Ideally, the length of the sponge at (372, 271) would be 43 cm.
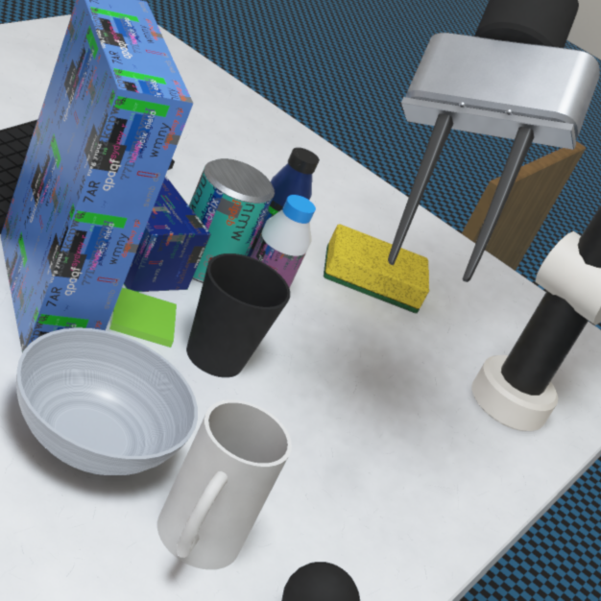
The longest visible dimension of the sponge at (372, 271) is 12 cm.
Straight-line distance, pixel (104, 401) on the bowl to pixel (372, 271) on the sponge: 40 cm.
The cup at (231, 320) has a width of 7 cm.
